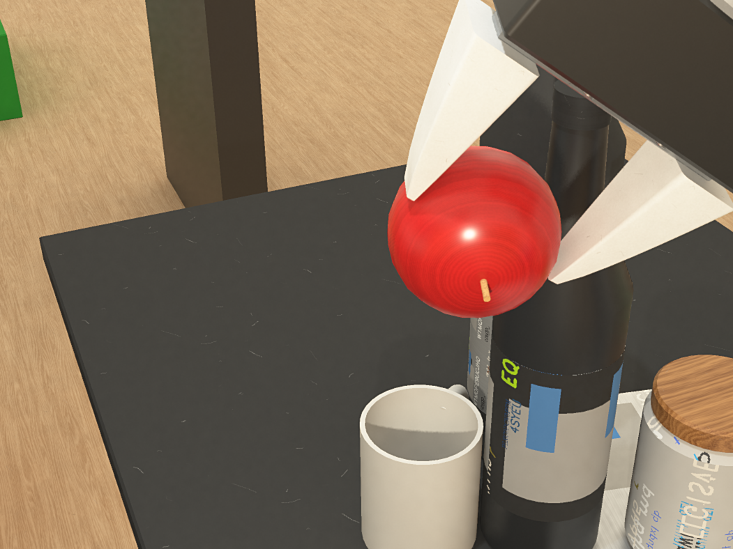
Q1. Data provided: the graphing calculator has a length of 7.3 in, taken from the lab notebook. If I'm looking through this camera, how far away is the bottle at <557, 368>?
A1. 22.4 in

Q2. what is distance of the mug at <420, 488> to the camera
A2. 24.2 in

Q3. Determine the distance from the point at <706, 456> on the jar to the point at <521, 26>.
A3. 13.6 in

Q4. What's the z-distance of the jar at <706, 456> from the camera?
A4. 23.1 in

